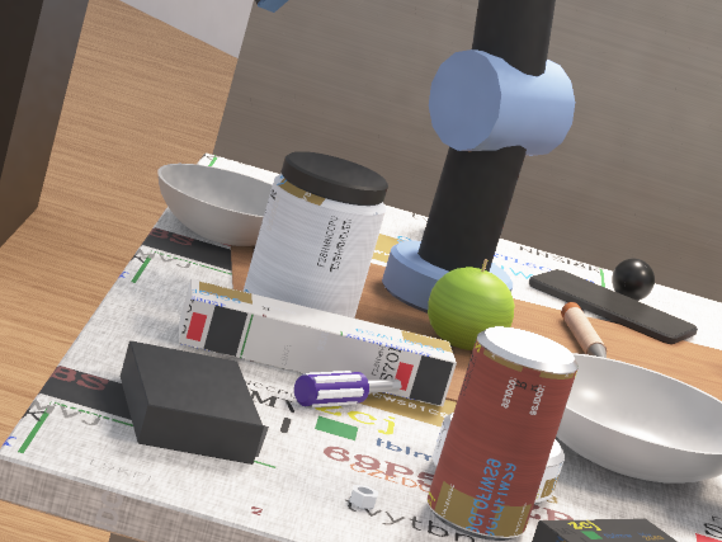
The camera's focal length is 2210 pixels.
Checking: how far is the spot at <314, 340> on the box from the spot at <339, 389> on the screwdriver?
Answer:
It comes to 6 cm.
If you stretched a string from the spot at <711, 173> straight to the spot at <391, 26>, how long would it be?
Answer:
I get 37 cm.
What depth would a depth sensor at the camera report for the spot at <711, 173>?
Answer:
Approximately 234 cm.
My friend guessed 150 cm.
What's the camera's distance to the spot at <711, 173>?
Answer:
234 cm or so.
